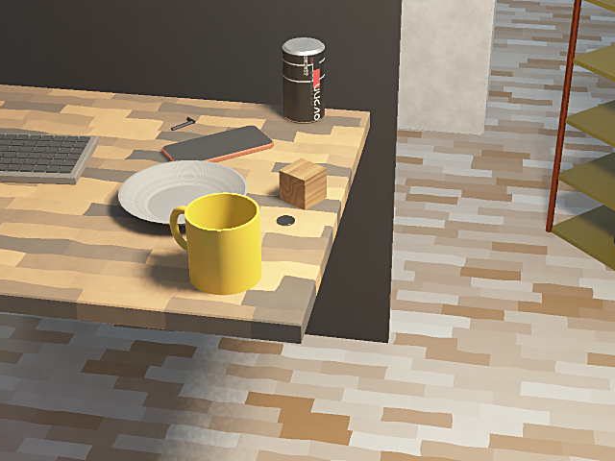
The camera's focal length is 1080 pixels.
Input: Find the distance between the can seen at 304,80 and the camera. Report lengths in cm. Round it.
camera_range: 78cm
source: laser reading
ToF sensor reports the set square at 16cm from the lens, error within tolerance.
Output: 78cm.
